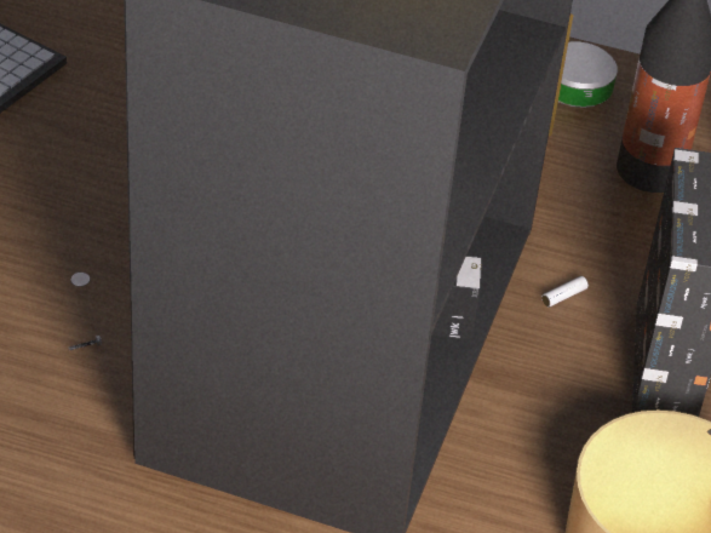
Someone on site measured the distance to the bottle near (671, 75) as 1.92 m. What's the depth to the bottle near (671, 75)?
1.92 m

